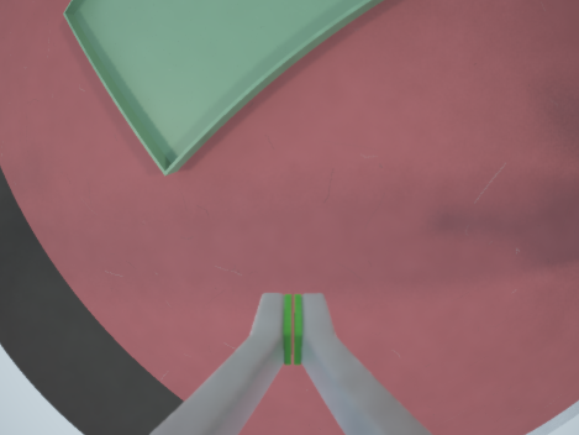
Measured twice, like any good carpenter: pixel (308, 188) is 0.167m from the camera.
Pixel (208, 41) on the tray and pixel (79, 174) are 0.172m apart.
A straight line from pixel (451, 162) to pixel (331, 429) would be 0.315m long.
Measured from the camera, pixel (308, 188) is 0.167m away.
